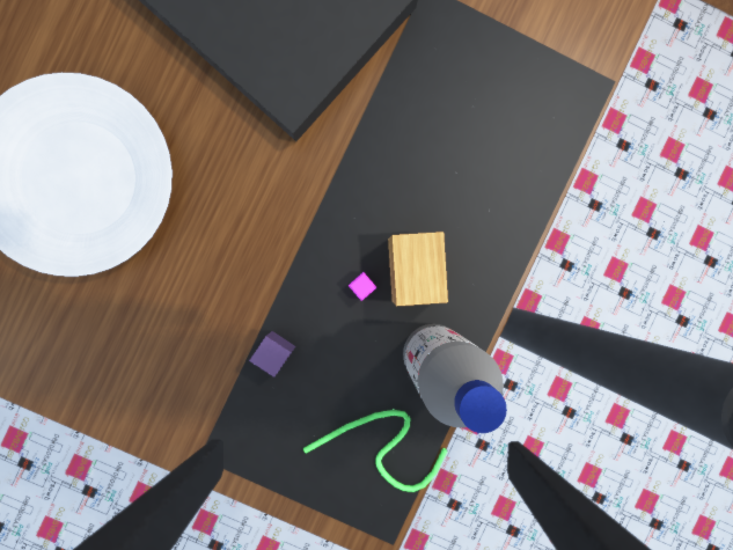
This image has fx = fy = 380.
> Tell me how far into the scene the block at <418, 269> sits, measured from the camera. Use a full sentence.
The block at <418, 269> sits 342mm from the camera.
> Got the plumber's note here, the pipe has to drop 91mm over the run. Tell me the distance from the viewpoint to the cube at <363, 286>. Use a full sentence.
The cube at <363, 286> sits 366mm from the camera.
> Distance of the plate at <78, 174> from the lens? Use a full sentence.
Seen from the camera, the plate at <78, 174> lies at a depth of 373mm.
